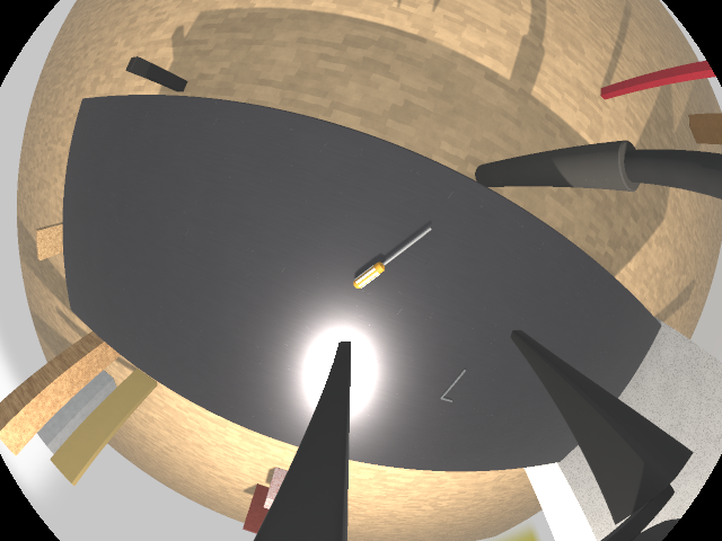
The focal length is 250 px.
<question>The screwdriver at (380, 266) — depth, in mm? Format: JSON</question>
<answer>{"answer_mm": 288}</answer>
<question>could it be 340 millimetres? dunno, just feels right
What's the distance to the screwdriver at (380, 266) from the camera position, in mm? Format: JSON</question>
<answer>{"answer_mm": 288}</answer>
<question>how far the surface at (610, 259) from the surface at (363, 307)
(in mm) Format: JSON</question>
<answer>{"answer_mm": 1492}</answer>
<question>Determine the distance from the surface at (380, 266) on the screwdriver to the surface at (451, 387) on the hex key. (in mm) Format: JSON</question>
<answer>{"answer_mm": 233}</answer>
